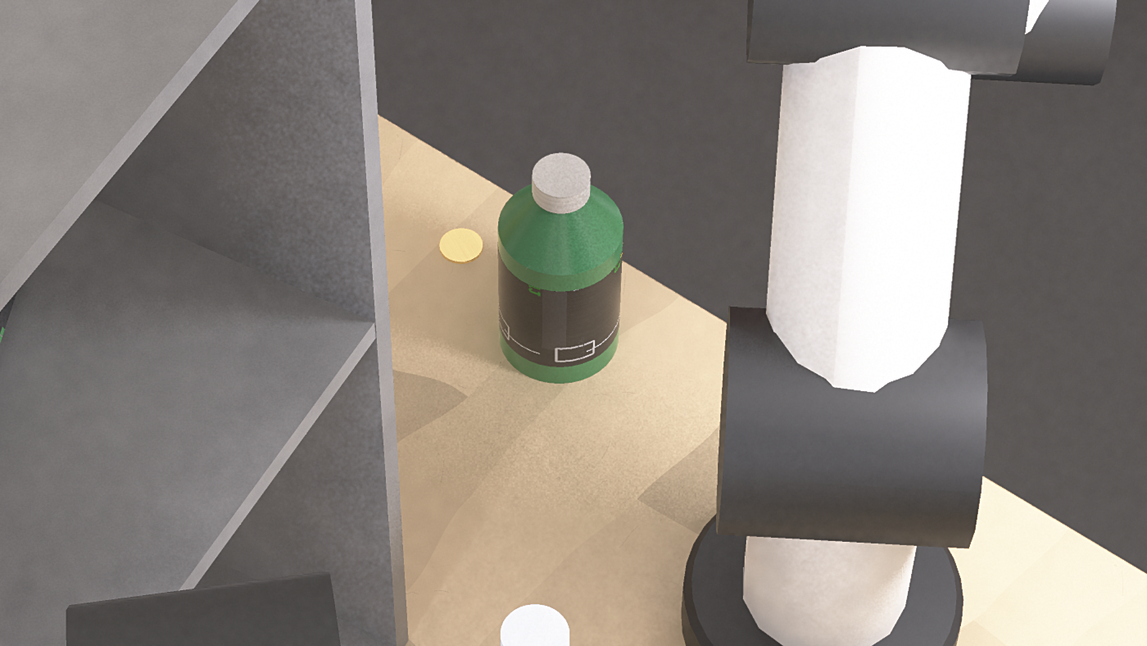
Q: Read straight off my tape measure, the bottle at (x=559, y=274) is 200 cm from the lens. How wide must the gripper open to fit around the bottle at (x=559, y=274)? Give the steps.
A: Distance ~ 200.0 cm (from the question)
Edges: (498, 268), (621, 268)
Size in pixels = 621 - 498 = 123 px
Focal length ~ 2950 px
Actual size = distance * size in pixels / focal length = 200.0 * 123 / 2950 = 8.3 cm
